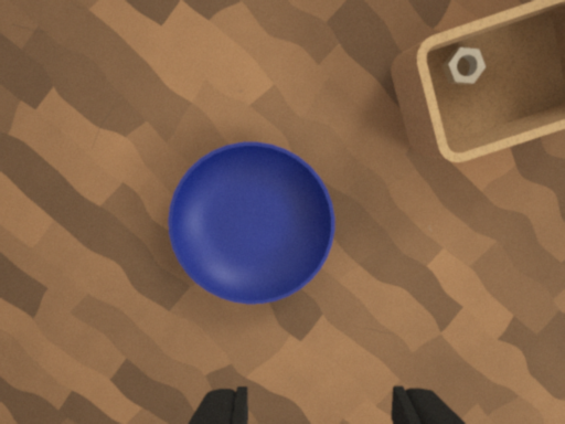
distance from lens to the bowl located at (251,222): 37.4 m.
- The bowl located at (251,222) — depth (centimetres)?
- About 37.4 centimetres, going by the photo. Is 37.4 m a typo?
